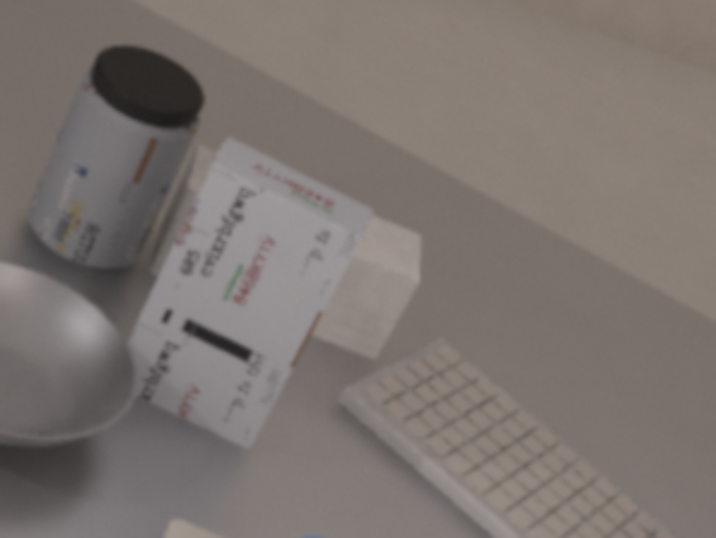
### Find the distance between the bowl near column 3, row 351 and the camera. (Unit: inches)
44.9 inches, roughly.

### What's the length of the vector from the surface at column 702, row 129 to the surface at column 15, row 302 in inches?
Straight line: 102.8 inches.

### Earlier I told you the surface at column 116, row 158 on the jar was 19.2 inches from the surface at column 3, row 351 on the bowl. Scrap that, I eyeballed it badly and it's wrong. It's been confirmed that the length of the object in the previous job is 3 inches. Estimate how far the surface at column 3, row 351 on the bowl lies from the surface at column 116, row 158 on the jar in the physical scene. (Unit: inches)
Close to 5.9 inches.

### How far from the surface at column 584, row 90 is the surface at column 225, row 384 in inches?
It comes to 95.6 inches.

